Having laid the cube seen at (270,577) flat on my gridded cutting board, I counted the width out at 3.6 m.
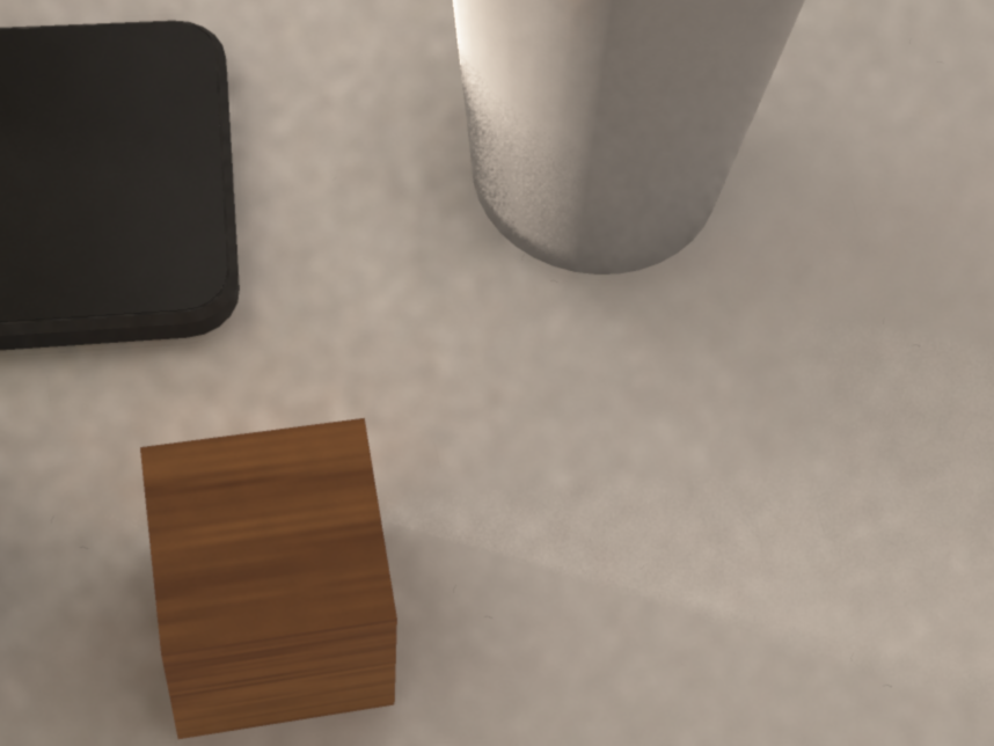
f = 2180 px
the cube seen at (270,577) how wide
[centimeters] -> I think there's been a mix-up: it looks like 3.6cm, not 3.6 m.
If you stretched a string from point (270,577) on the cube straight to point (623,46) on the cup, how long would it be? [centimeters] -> 10.1cm
